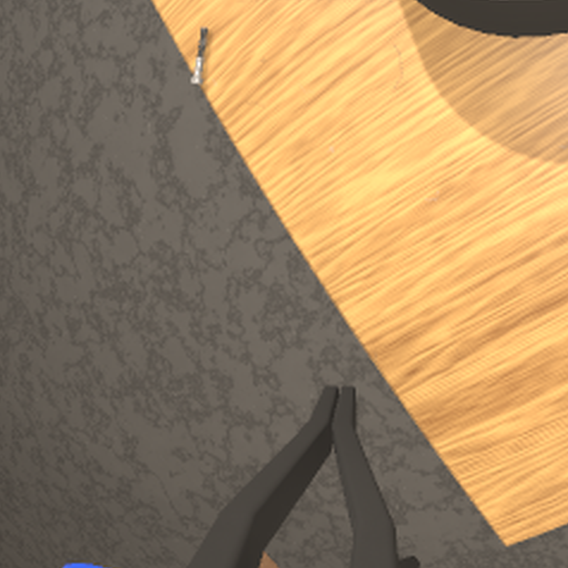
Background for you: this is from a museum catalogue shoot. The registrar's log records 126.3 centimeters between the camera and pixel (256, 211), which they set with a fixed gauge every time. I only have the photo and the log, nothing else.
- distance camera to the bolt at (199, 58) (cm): 18.4
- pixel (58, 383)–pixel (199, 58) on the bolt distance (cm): 186.4
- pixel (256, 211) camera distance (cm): 126.3
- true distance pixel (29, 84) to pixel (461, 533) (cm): 182.2
